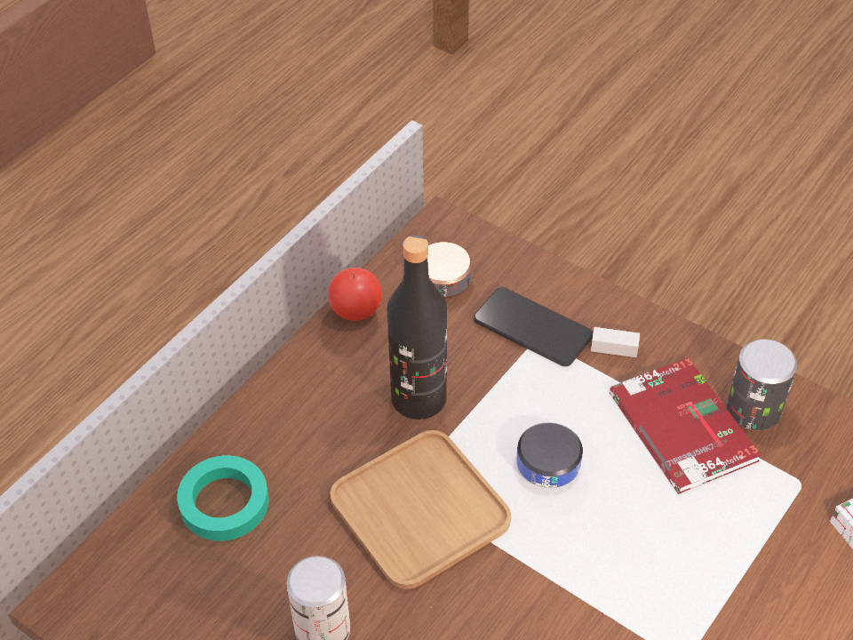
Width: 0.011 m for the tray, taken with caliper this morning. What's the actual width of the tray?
It looks closer to 0.18 m, so I'd double-check that 0.011 m.
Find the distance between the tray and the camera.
1.69 m
